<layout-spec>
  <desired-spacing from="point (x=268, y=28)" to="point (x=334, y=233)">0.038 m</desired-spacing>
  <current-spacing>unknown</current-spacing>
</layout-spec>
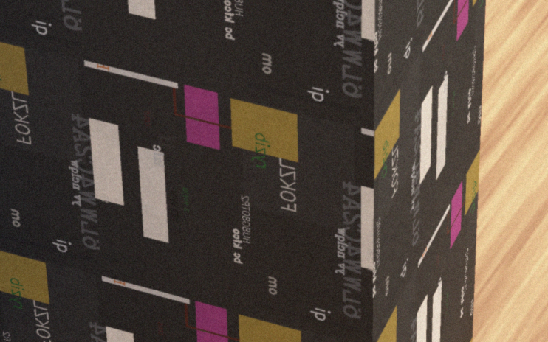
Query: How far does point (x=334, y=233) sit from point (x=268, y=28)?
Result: 0.045 m
